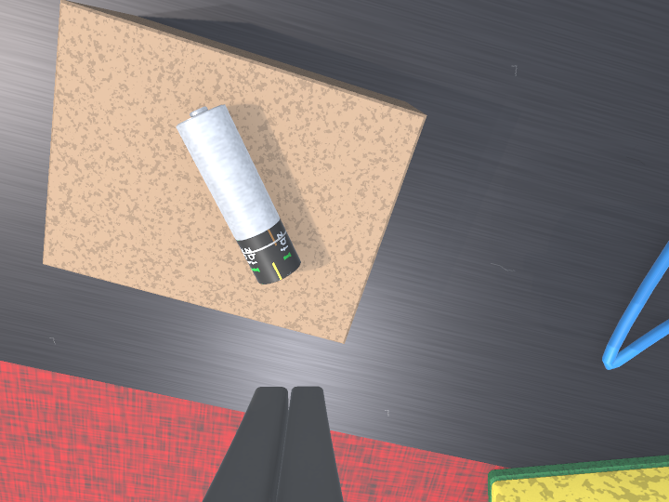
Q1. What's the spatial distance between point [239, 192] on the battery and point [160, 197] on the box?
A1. The vector from point [239, 192] on the battery to point [160, 197] on the box has a length of 31 millimetres.

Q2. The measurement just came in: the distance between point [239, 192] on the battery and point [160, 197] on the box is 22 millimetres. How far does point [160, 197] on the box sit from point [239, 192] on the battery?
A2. The vector from point [239, 192] on the battery to point [160, 197] on the box has a length of 22 millimetres.

